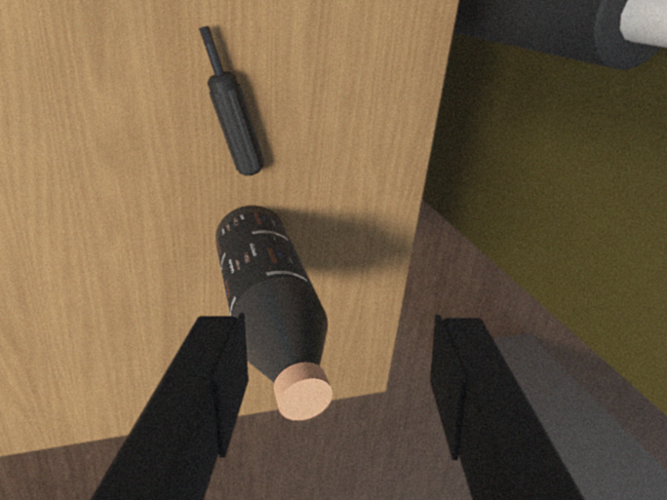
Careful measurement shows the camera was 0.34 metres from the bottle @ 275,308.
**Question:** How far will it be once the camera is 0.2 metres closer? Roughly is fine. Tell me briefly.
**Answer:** That comes to 0.14 metres.

